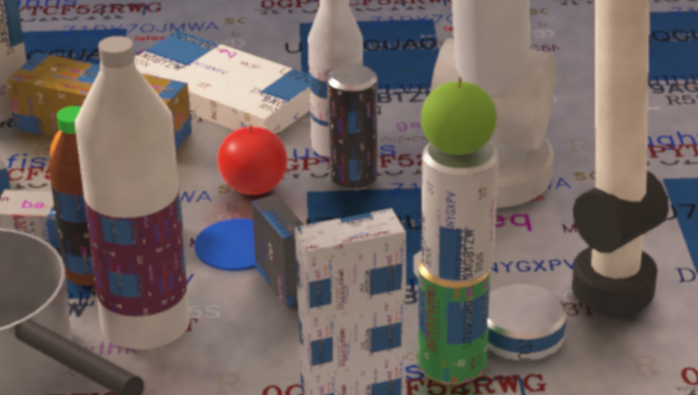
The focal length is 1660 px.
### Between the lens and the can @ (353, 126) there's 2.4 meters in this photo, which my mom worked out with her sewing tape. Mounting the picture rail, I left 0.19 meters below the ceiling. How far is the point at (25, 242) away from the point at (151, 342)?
Roughly 0.21 meters

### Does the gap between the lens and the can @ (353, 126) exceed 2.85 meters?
No

